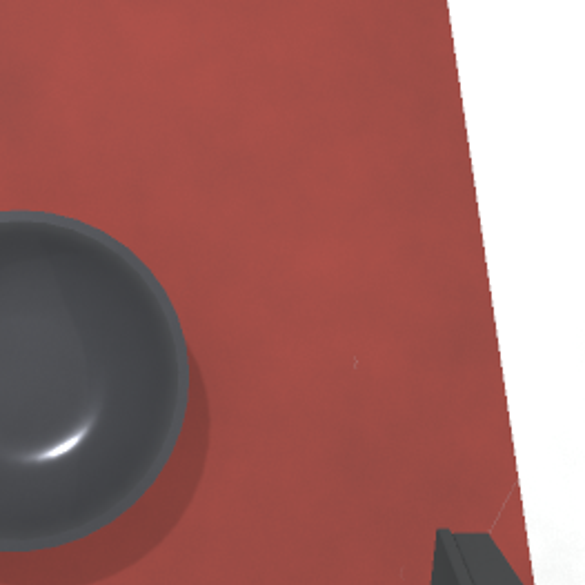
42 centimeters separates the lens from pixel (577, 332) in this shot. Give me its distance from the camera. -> 42 centimeters
